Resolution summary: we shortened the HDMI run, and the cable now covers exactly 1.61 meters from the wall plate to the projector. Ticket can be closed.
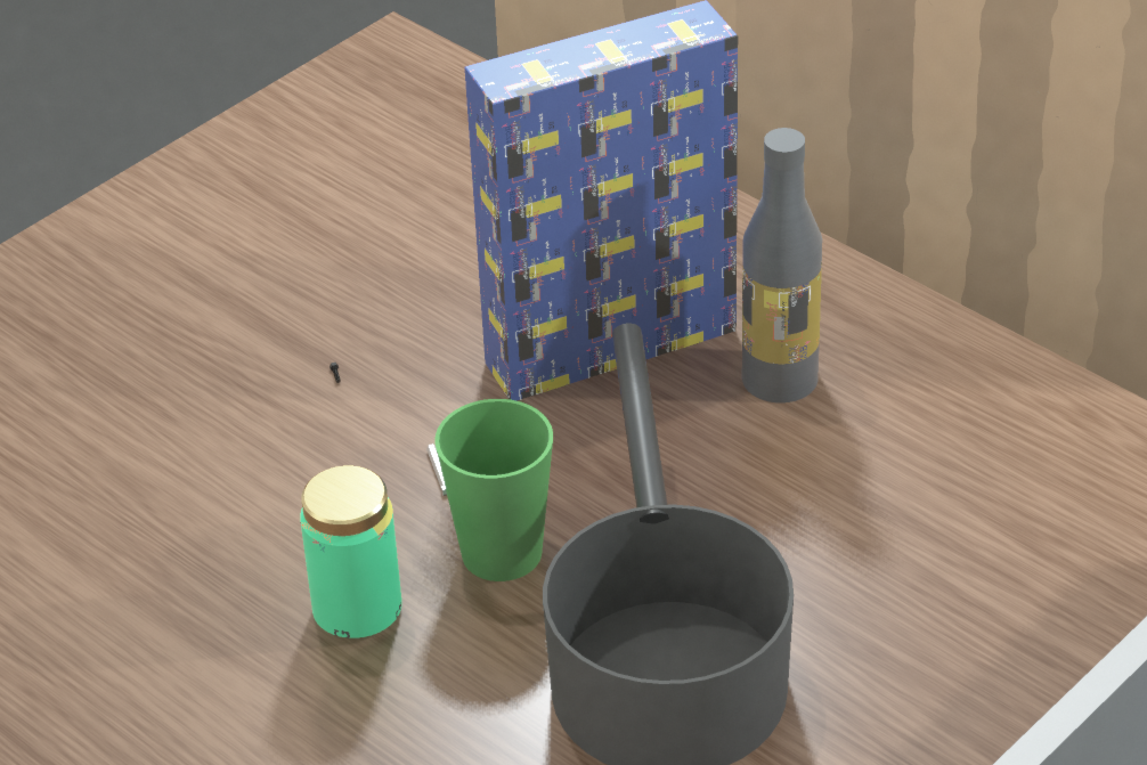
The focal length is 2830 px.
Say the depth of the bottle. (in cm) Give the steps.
True size ~ 5.9 cm
Endpoints: (742, 265), (821, 265)
Apparent size = 821 - 742 = 79 px
Distance = focal length * true size / apparent size = 2830 * 5.9 / 79 = 211.4 cm
